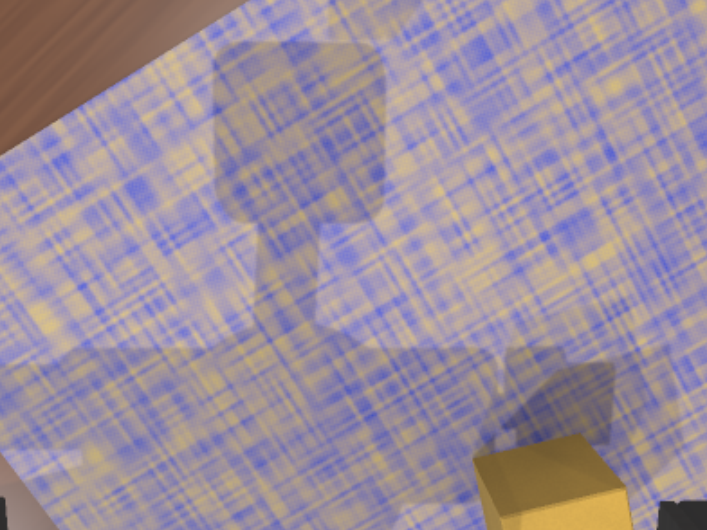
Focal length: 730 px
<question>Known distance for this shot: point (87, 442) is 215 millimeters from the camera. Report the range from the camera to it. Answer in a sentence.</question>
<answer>That's 215 millimeters.</answer>
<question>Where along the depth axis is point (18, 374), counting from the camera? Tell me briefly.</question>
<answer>Depth: 209 millimeters.</answer>
